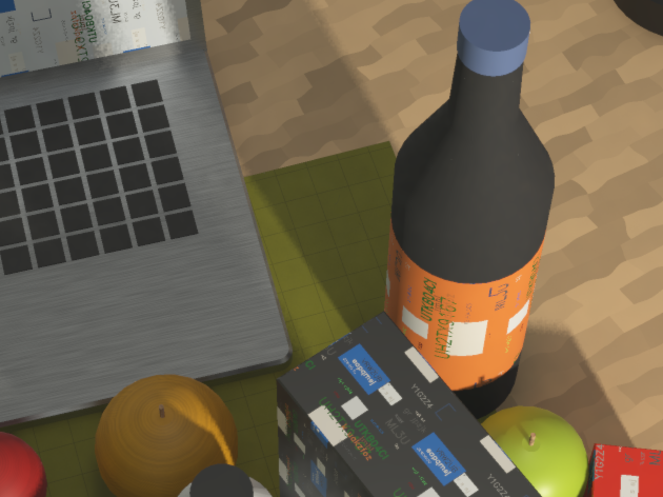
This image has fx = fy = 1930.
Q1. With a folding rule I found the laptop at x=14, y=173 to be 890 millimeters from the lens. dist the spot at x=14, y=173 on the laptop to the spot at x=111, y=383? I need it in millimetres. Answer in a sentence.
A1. I get 120 millimeters.

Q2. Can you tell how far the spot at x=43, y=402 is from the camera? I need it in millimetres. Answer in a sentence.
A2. That's 828 millimeters.

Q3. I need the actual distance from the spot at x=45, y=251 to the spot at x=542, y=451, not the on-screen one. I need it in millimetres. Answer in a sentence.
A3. It comes to 246 millimeters.

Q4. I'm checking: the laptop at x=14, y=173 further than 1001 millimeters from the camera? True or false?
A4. false

